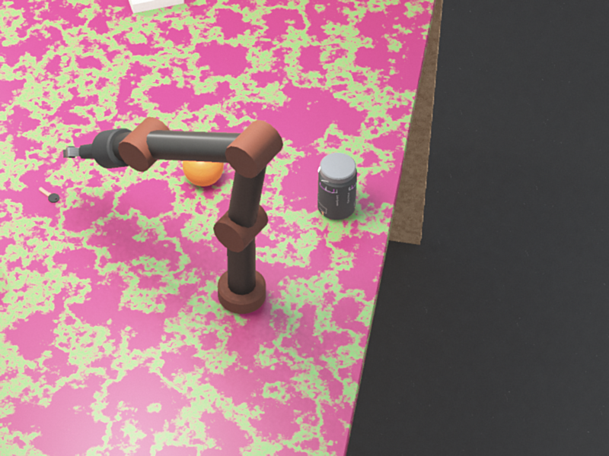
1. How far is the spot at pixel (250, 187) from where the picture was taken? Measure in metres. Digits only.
3.4
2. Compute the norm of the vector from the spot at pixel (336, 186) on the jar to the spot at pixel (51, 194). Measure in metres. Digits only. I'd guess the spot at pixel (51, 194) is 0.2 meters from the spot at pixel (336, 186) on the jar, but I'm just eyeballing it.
0.5
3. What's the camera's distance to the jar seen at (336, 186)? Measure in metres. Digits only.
3.7
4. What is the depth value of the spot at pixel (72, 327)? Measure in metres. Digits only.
3.6
